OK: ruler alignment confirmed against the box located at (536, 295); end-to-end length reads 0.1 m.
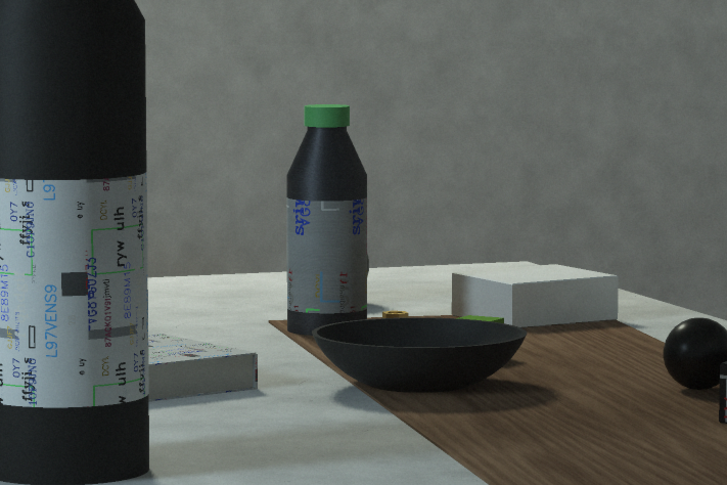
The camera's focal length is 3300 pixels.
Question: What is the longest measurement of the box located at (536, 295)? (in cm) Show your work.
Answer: Actual size = 10.0 cm, as given
No estimate is needed, so the answer is 10.0 cm.
